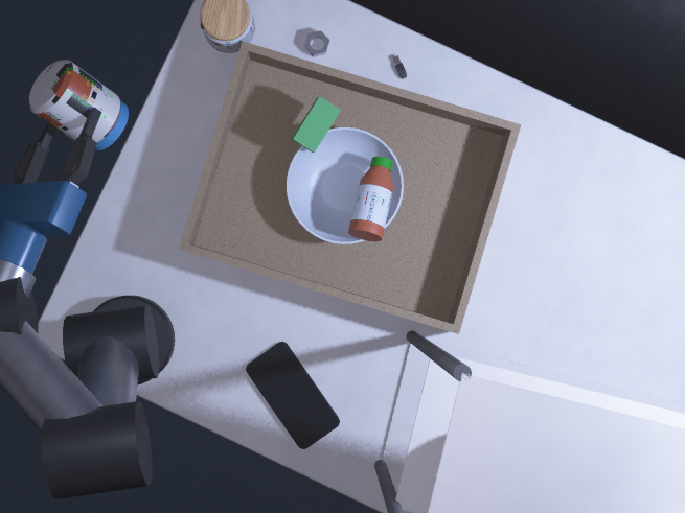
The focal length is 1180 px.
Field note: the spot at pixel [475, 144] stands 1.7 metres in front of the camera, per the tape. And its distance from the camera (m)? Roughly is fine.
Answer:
1.7 metres
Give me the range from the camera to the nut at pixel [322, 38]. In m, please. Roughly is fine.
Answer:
1.68 metres
